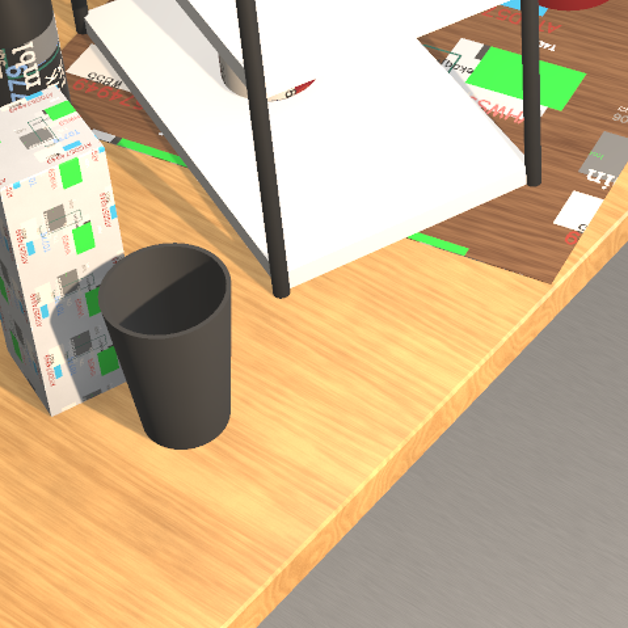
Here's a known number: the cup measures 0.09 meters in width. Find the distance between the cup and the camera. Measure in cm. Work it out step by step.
Actual span = 9.0 cm (as stated)
Edge pixels: (113, 346), (230, 346)
Apparent span = 230 - 113 = 117 px
Focal length ~ 2290 px
Distance = focal length * actual span / apparent span = 2290 * 9.0 / 117 = 176.2 cm
